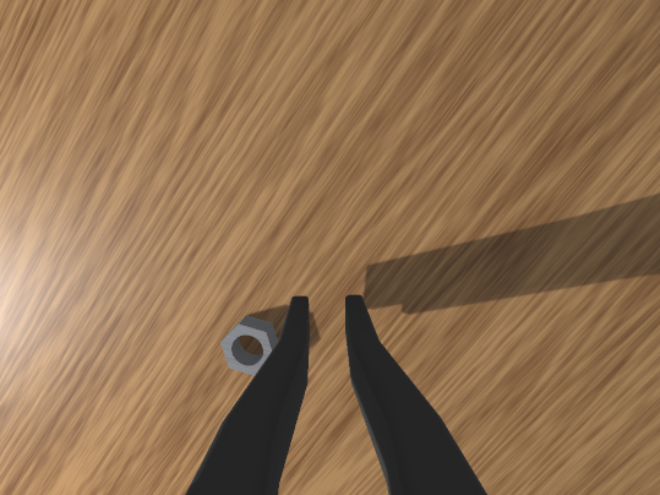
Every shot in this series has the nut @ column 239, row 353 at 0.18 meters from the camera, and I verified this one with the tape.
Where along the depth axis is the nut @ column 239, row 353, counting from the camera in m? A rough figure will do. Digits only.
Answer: 0.18
